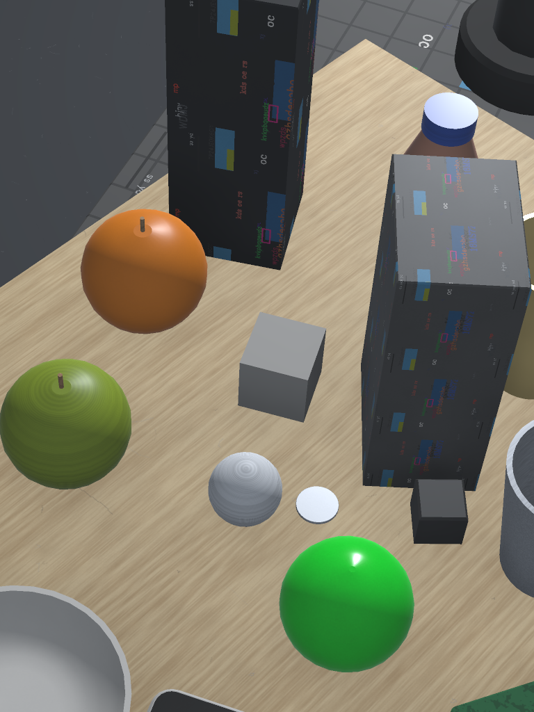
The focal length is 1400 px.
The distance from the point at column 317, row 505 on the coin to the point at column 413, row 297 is 16.2 centimeters.
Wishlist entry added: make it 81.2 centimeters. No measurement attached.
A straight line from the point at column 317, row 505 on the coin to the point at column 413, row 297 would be 16.2 centimeters long.
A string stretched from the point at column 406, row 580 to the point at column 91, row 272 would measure 26.1 centimeters.
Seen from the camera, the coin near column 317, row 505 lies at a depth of 76.7 centimeters.
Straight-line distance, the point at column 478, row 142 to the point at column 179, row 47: 27.9 centimeters.
